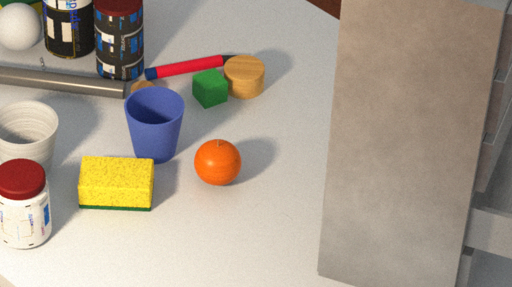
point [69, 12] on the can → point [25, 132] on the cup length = 0.7 feet
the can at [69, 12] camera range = 7.1 feet
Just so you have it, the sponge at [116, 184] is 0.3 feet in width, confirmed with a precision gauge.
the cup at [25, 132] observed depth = 6.7 feet
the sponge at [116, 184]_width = 0.3 feet
